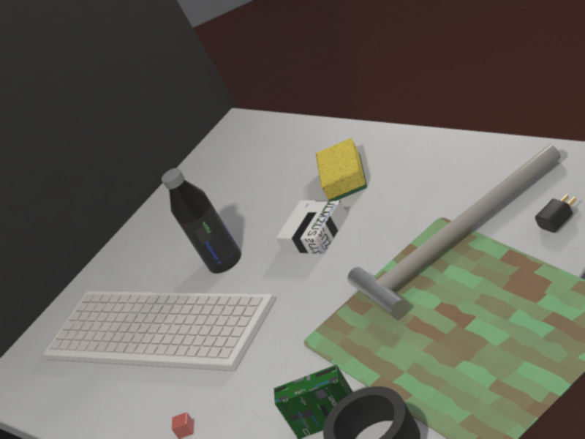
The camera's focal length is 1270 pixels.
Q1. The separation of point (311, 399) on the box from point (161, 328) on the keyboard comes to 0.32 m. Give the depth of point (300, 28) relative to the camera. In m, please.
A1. 3.25 m.

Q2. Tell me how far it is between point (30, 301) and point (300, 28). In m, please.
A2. 1.68 m.

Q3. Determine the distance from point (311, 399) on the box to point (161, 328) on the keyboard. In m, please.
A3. 0.32 m.

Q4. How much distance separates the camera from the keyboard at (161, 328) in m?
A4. 1.57 m.

